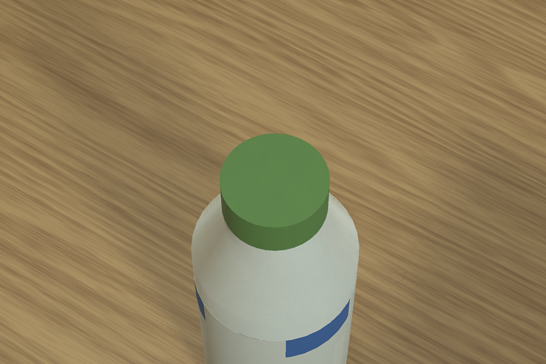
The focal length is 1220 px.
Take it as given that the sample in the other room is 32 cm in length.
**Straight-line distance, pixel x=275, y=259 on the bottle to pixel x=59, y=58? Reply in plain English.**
Estimated: 20.7 cm.

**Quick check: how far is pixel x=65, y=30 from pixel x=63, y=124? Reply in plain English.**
My estimate is 4.8 cm.

